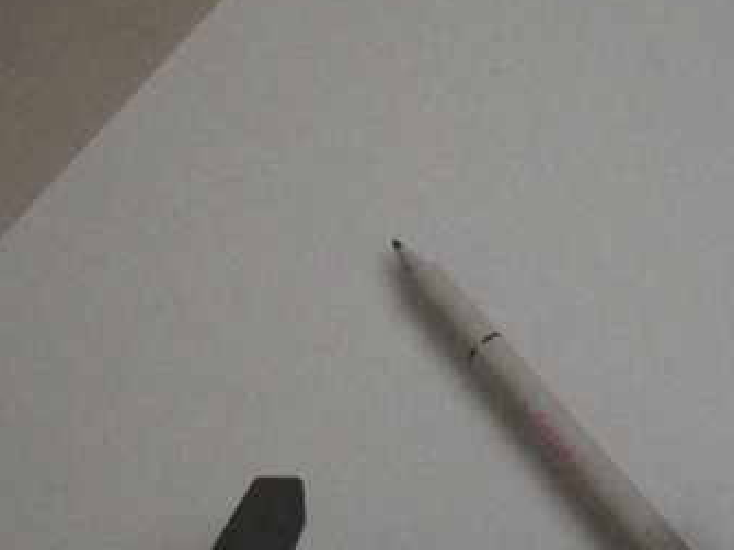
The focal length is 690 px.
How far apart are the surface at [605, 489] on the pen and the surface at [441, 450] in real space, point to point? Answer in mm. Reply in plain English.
I'd say 35 mm.
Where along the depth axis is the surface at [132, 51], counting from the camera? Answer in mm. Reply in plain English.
Roughly 1414 mm from the viewpoint.
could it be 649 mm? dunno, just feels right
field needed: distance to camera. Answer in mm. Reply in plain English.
Somewhere near 1414 mm.
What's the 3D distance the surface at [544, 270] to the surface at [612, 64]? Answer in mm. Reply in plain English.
Estimated: 79 mm.
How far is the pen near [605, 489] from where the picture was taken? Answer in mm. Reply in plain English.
Estimated at 125 mm.
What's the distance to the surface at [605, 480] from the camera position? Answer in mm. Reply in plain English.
Roughly 126 mm from the viewpoint.
